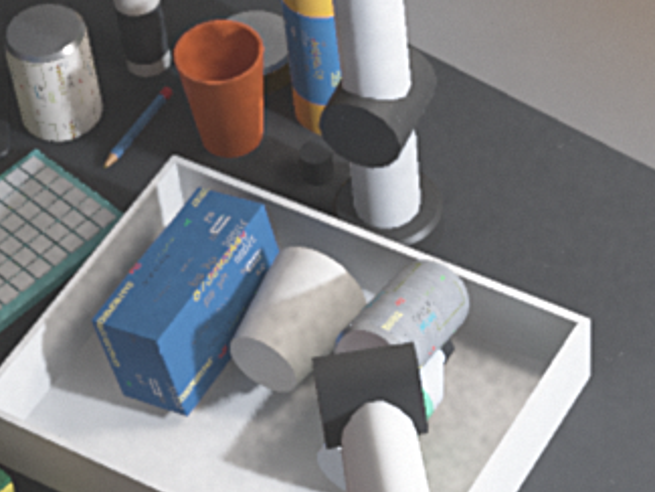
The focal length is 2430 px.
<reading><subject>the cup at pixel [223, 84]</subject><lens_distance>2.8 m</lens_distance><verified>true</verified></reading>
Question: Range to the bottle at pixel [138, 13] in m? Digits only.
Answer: 2.93

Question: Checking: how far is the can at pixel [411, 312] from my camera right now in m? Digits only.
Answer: 2.52

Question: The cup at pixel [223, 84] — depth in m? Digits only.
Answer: 2.8

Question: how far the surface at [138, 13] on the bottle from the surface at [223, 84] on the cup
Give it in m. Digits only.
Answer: 0.2

